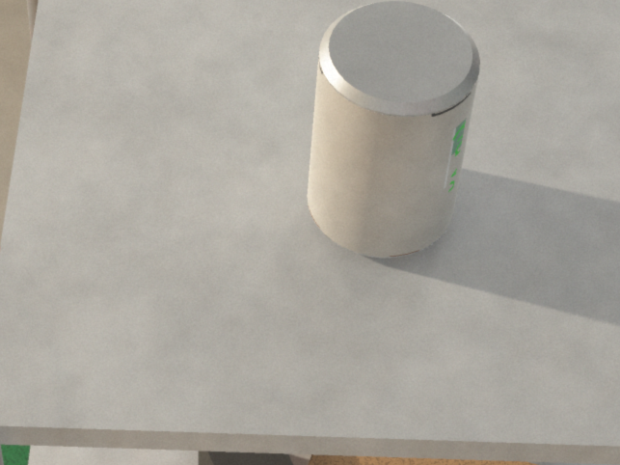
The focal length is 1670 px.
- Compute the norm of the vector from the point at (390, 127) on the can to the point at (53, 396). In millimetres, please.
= 197
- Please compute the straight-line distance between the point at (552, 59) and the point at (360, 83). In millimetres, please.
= 209
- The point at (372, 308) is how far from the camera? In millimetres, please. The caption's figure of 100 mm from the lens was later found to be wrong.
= 804
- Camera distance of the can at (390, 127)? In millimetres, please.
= 747
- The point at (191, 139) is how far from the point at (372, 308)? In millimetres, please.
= 140
